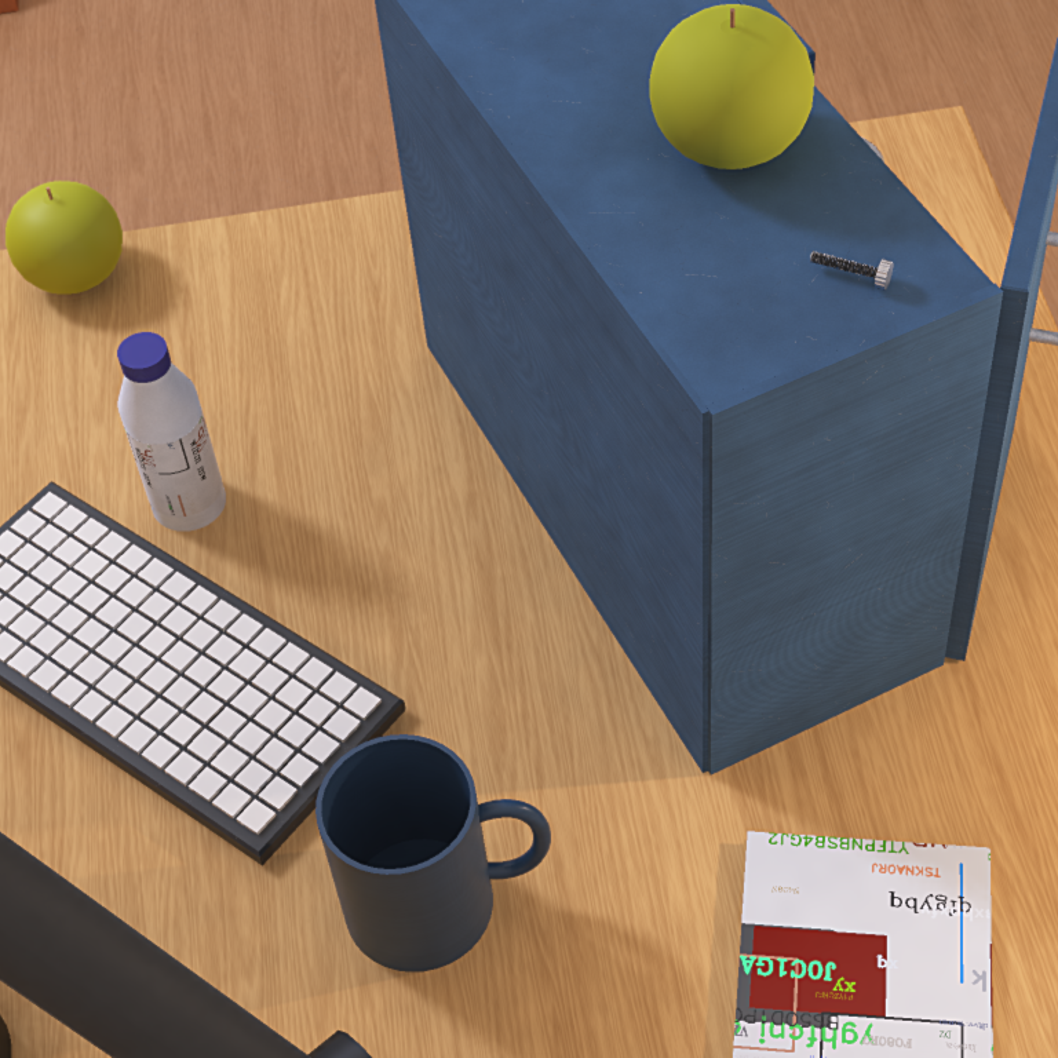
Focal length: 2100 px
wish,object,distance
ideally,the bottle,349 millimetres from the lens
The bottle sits 1288 millimetres from the camera.
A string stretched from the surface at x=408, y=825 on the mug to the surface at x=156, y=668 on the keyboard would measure 197 millimetres.
